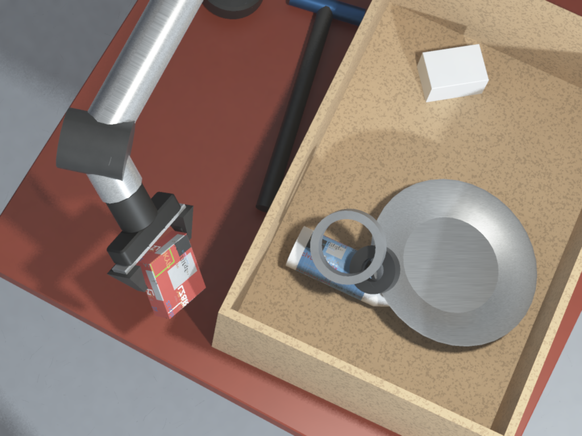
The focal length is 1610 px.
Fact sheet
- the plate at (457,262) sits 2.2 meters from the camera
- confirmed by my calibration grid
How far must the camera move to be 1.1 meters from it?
1.1 meters.
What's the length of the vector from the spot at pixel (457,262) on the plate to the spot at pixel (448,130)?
0.21 meters.
